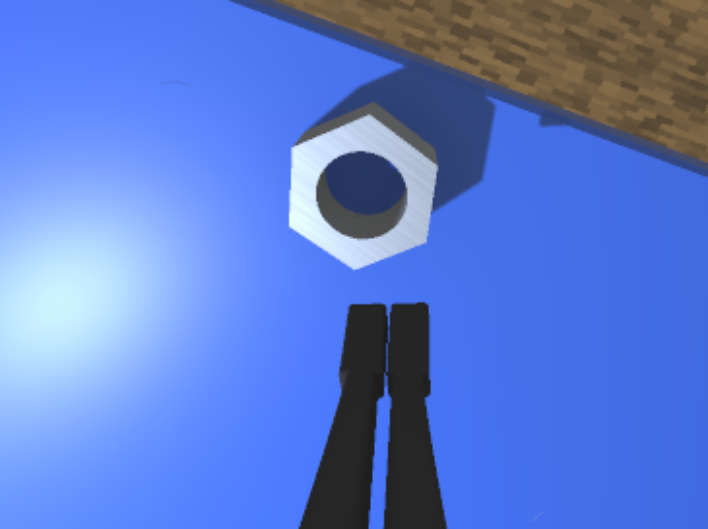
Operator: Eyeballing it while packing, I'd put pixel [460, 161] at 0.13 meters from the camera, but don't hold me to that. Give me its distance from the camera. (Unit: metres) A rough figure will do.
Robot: 0.17 meters
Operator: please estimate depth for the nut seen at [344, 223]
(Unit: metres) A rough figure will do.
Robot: 0.17 meters
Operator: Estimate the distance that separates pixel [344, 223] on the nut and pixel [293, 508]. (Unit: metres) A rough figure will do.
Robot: 0.13 meters
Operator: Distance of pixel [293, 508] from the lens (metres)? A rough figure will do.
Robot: 0.24 meters
